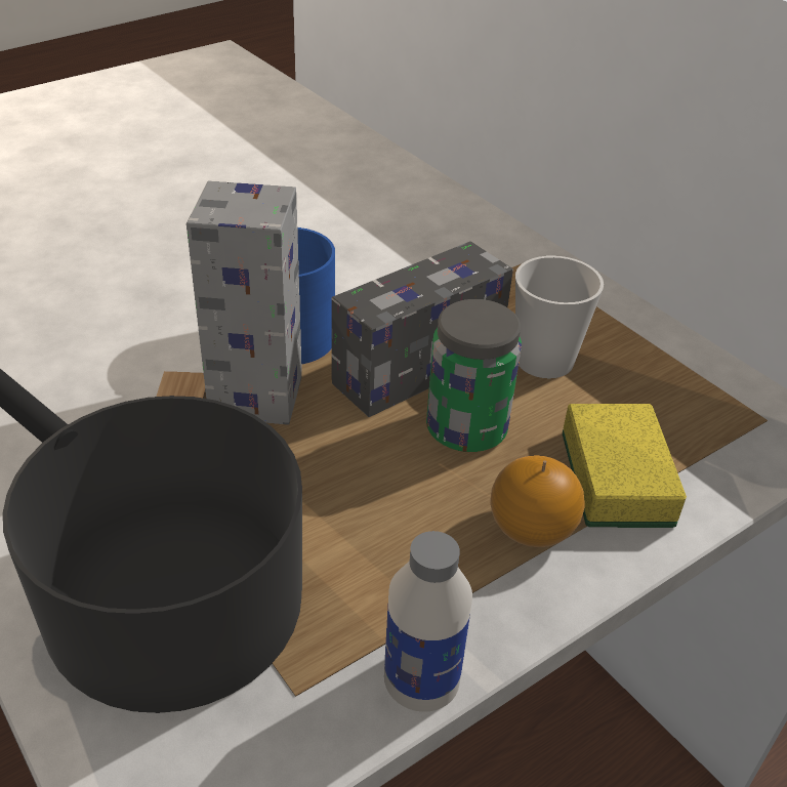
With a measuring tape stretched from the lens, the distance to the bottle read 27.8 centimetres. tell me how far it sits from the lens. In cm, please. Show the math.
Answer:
Distance from the camera ≈ 27.8 cm, as given
So the depth is 27.8 cm.
